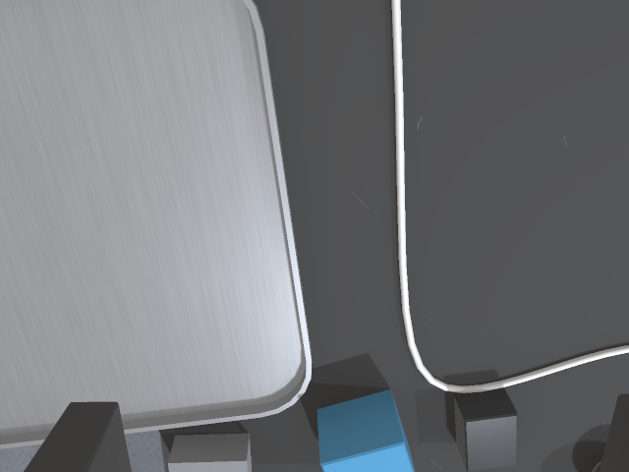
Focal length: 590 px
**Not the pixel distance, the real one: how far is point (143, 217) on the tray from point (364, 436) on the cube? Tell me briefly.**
160 mm

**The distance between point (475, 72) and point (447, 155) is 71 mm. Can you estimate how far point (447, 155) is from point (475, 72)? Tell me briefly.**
According to the information above, 71 mm.

